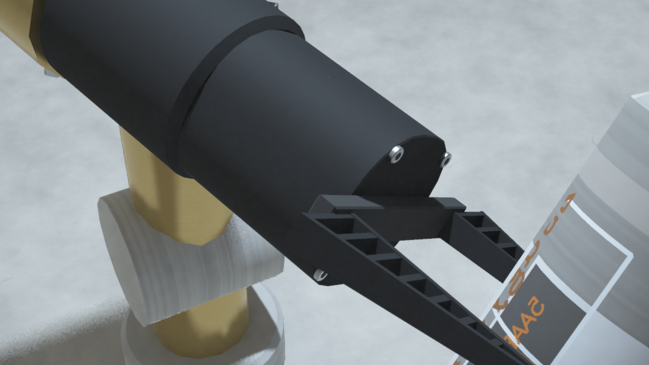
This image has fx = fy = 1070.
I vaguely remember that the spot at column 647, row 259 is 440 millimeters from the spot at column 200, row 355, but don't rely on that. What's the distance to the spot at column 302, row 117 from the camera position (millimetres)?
290 millimeters.
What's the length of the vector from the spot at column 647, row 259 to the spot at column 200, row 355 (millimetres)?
478 millimeters.
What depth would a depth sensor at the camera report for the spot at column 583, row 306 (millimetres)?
245 millimeters.
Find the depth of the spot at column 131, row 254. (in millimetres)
603 millimeters.
